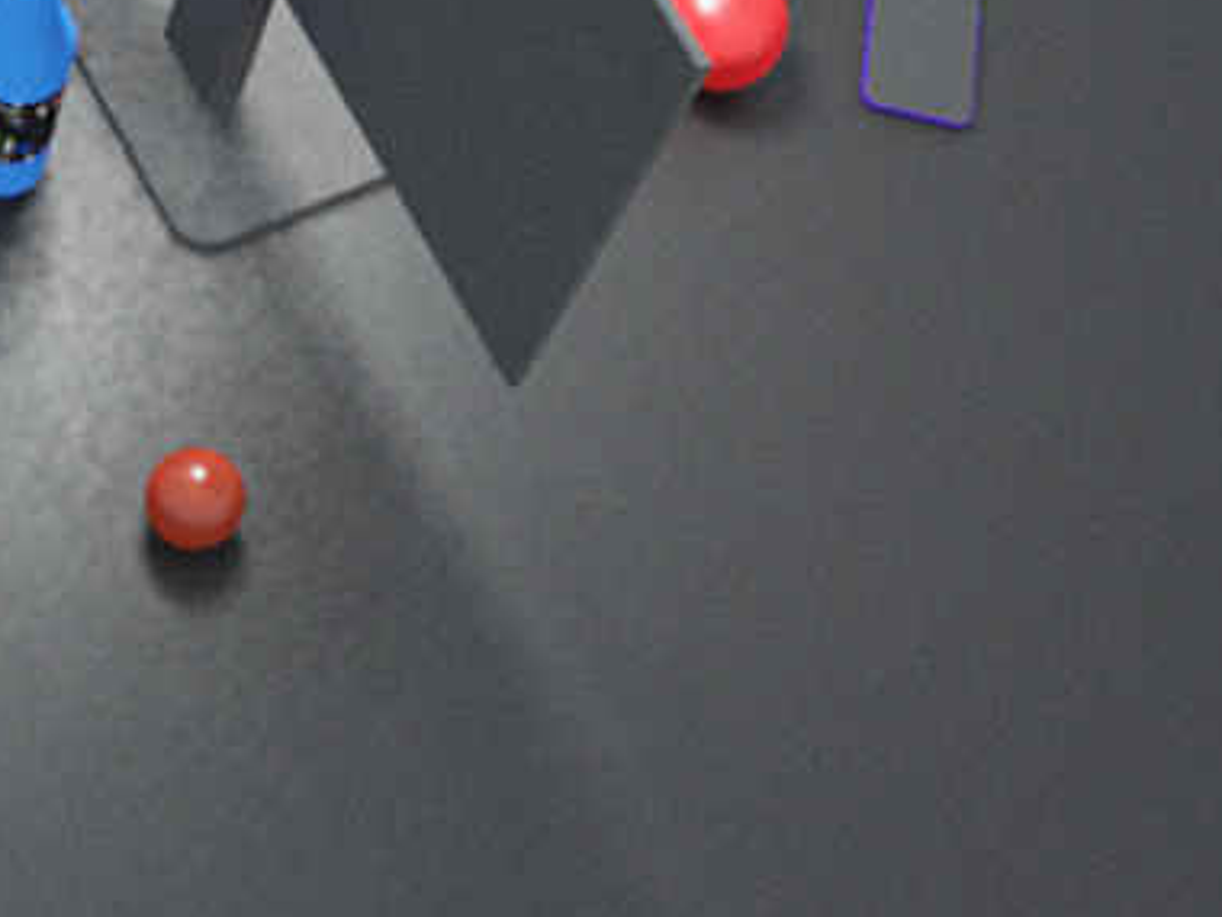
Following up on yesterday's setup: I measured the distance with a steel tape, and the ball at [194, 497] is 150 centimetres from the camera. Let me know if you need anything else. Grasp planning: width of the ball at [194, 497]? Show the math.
Depth ≈ 150.0 cm, as given
Edge pixels: (146, 497), (242, 497)
Apparent size = 242 - 146 = 96 px
Focal length ≈ 3340 px
Real size = depth × apparent size / focal length = 150.0 × 96 / 3340 = 4.3 cm
